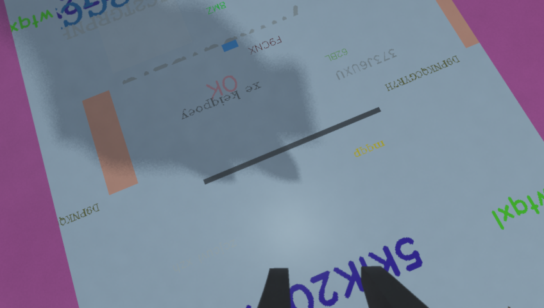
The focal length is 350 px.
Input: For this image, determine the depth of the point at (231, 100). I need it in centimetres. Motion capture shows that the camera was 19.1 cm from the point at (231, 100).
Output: 19.1 cm.
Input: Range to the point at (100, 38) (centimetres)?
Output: 20.6 cm.
